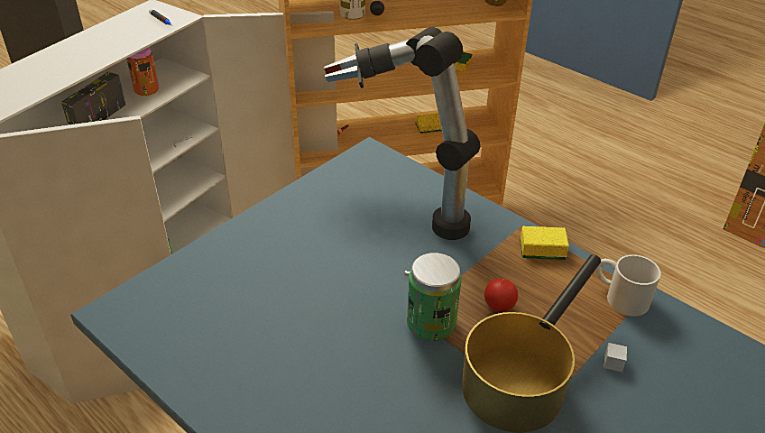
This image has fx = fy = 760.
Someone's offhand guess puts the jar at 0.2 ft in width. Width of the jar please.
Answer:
It measures about 0.3 ft.
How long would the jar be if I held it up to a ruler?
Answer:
I'd put the jar at 0.5 ft.
